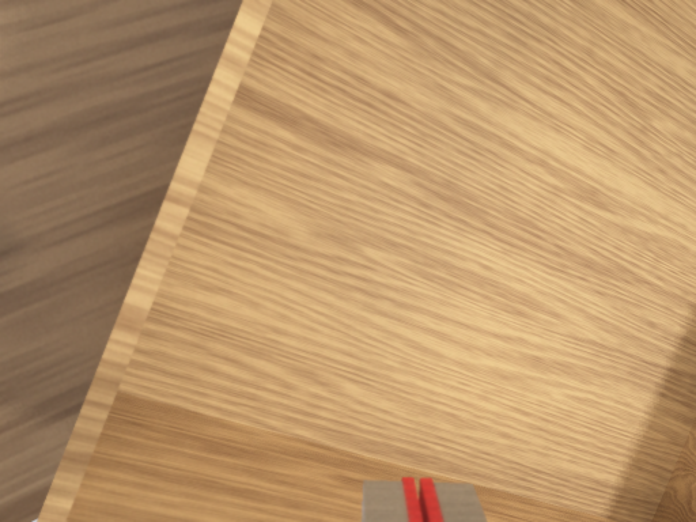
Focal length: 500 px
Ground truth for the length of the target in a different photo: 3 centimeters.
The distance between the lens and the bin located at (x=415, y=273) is 19 centimeters.
